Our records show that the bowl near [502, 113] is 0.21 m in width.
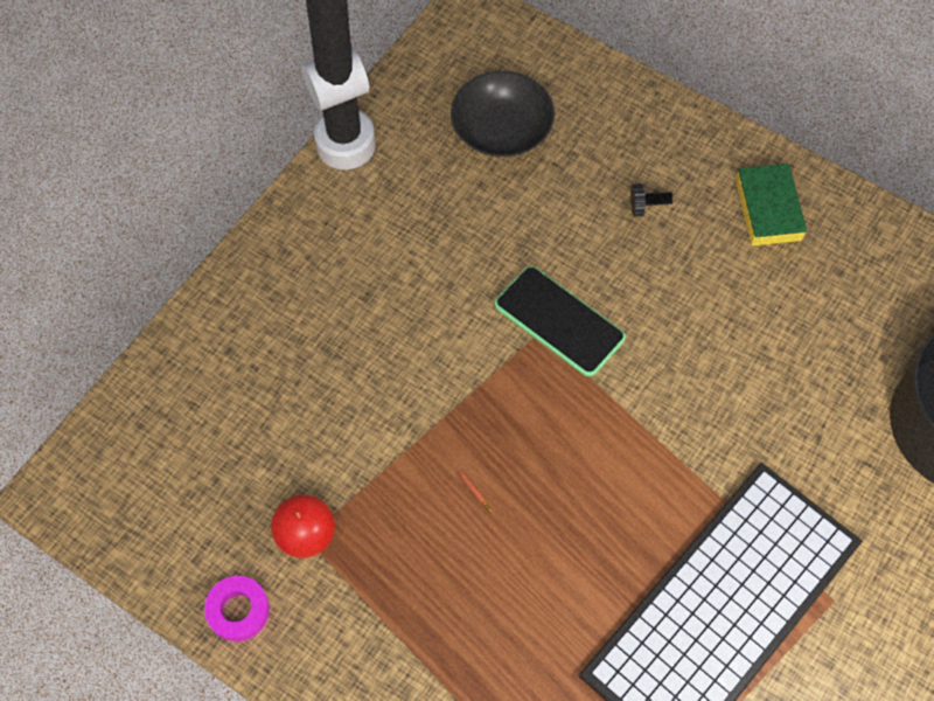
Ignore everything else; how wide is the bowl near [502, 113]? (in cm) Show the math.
Actual size ≈ 21.0 cm, as given
No estimate is needed, so the answer is 21.0 cm.
